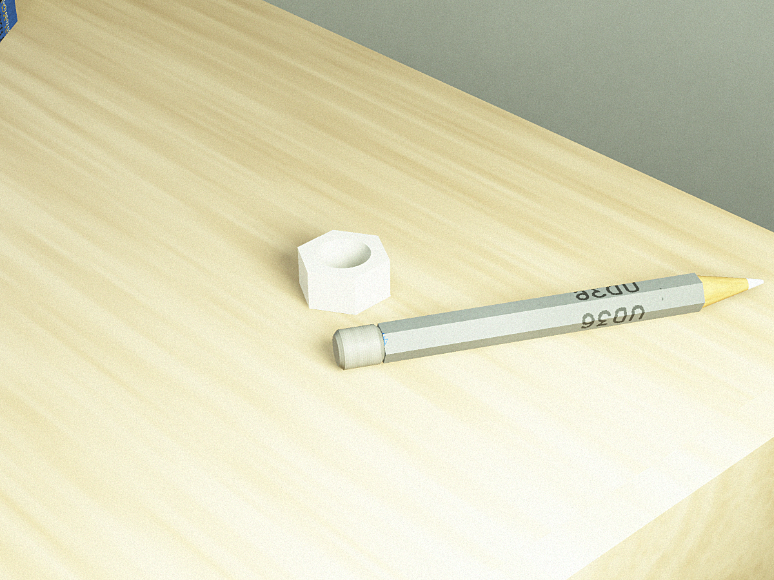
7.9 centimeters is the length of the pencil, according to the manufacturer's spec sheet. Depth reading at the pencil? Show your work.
Actual size ~ 7.9 cm (as stated)
Edges: (334, 350), (763, 280)
Size in the image = sqrt((763 - 334)**2 + (350 - 280)**2) = 435 px
Focal length ~ 1750 px
Depth = focal length * actual size / size in the image = 1750 * 7.9 / 435 = 31.8 cm
